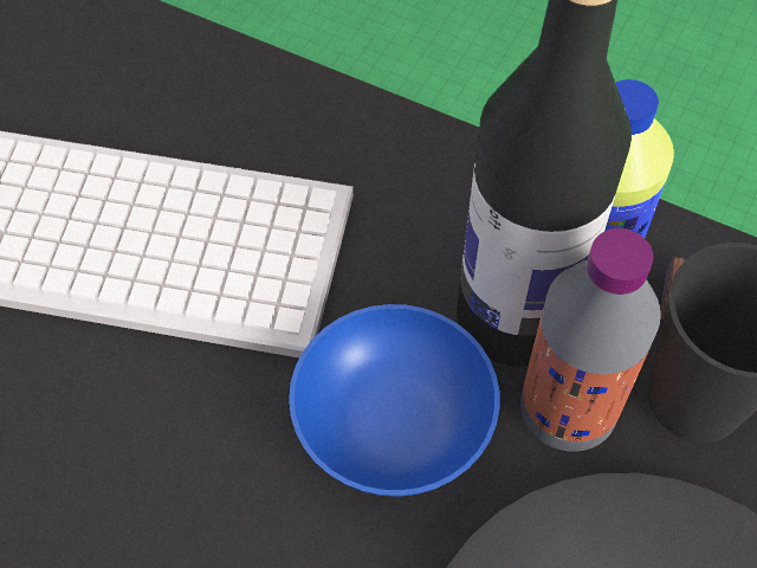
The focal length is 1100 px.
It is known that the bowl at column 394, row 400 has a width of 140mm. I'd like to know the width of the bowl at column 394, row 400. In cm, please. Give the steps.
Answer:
Actual size ≈ 14.0 cm (from the question)
Answer: 14.0 cm
